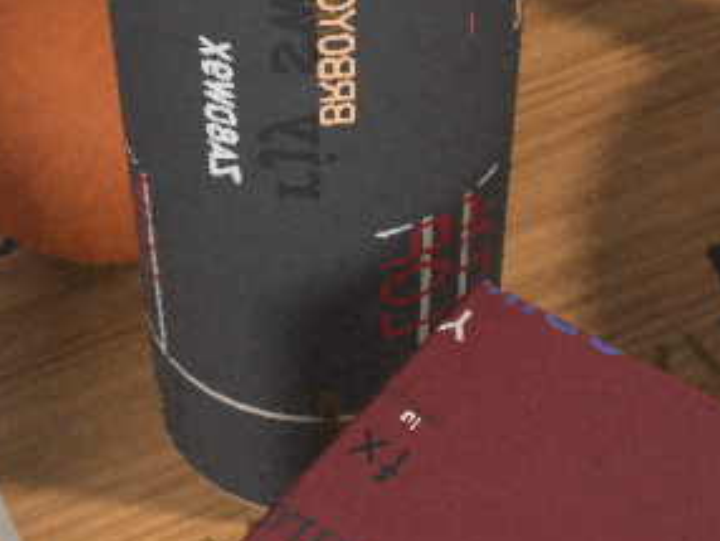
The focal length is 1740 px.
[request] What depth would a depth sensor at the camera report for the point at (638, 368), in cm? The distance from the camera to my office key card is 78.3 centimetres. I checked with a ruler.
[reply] 18.1 cm.
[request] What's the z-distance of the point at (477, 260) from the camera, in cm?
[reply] Around 23.5 cm.
